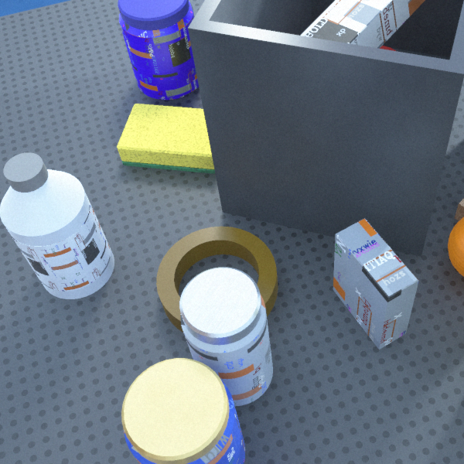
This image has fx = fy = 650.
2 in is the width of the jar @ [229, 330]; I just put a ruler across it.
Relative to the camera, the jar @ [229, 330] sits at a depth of 15 in.
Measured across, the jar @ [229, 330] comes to 2 in.
